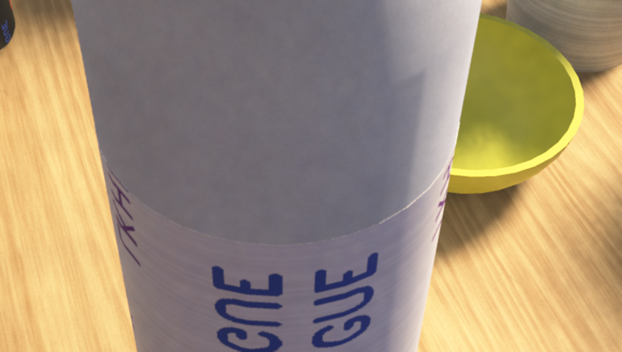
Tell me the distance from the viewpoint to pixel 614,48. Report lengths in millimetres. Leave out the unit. 438
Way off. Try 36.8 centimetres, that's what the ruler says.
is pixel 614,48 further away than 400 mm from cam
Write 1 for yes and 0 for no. 0
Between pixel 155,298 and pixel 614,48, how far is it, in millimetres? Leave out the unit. 237
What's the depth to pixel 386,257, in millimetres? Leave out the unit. 173
